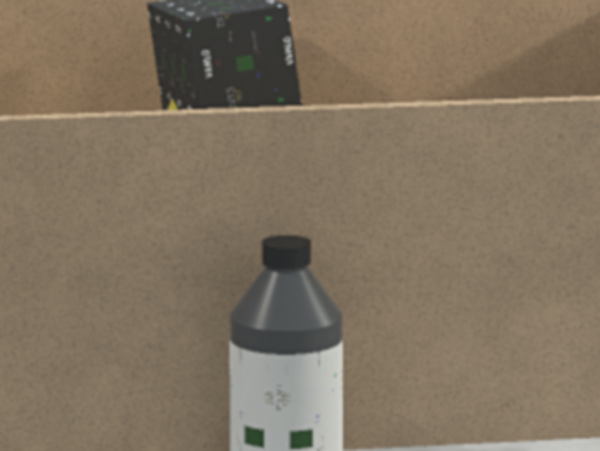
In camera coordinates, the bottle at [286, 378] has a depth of 2.3 m.
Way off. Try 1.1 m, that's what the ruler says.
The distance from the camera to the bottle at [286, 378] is 1.1 m.
